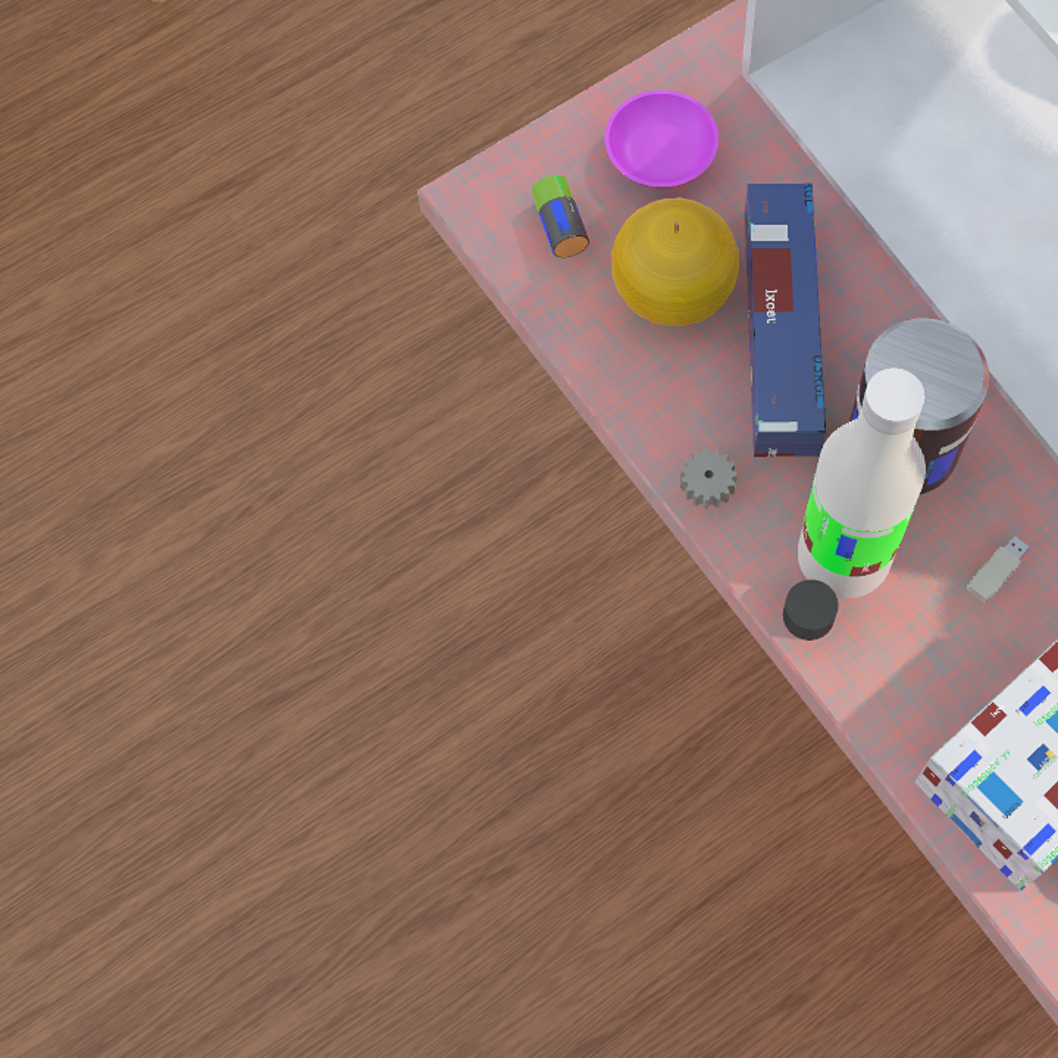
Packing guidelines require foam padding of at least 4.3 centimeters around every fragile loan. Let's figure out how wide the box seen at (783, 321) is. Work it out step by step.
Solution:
Depth ≈ 112.7 cm
Opposite edges: (748, 321), (819, 318)
Apparent size = √((819 − 748)² + (321 − 318)²) = 71 px
Focal length ≈ 1750 px
True size = depth × apparent size ÷ focal length = 112.7 × 71 ÷ 1750 = 4.6 cm
